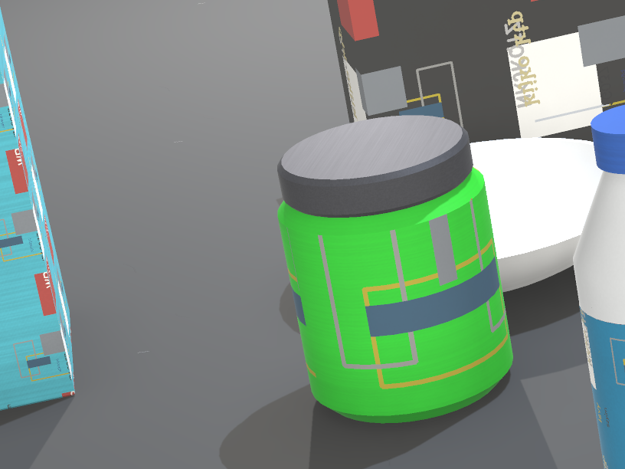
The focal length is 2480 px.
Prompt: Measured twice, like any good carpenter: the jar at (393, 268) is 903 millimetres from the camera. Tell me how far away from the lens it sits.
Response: 903 millimetres

